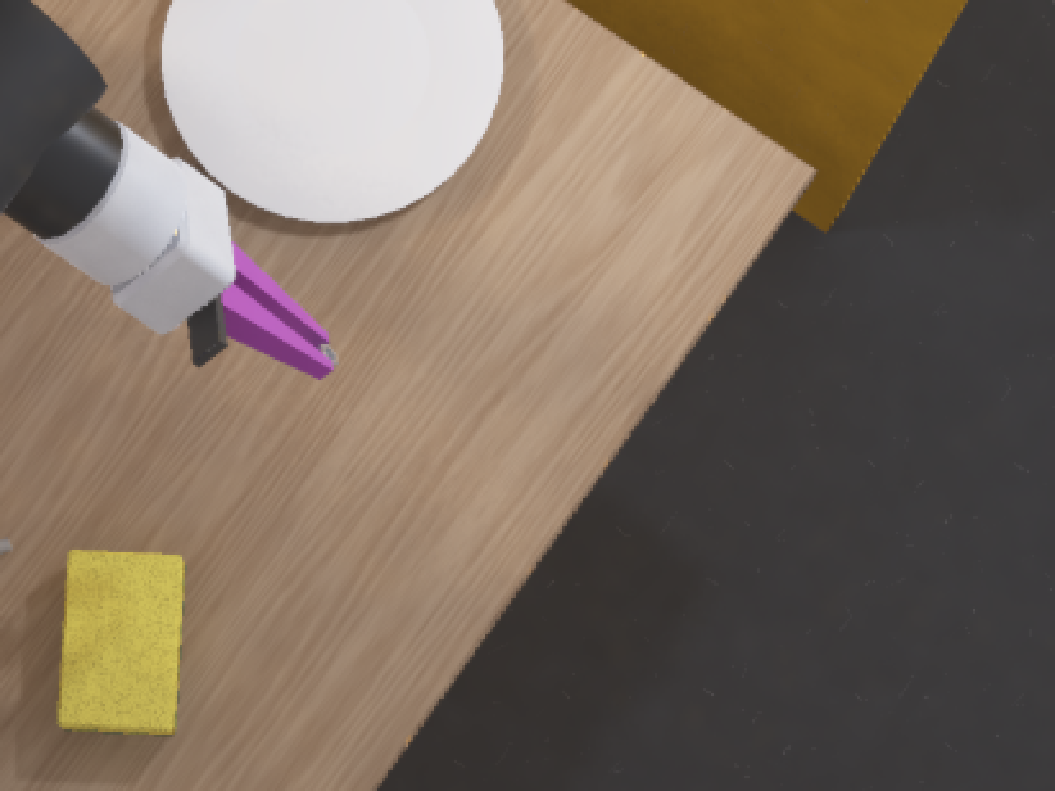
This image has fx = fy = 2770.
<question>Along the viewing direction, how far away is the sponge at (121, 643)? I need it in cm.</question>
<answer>Roughly 163 cm.</answer>
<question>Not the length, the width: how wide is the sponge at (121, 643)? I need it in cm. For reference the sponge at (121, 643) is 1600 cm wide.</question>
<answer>About 7 cm, going by the photo. Is 1600 cm a typo?</answer>
